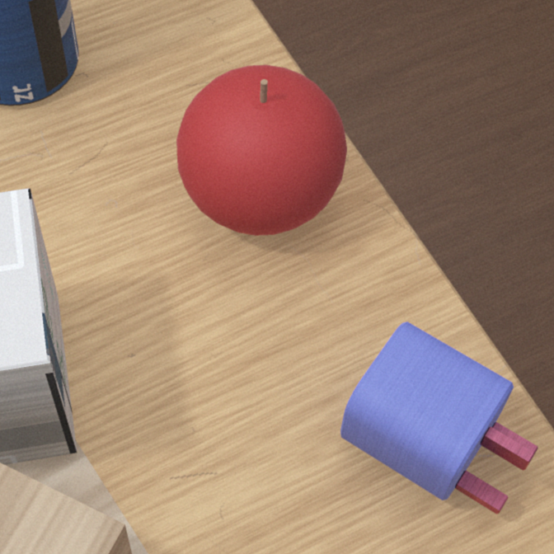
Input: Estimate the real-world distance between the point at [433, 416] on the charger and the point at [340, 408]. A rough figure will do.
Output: 5 cm
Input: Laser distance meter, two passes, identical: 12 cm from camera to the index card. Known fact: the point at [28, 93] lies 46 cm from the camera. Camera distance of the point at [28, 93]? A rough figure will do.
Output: 46 cm
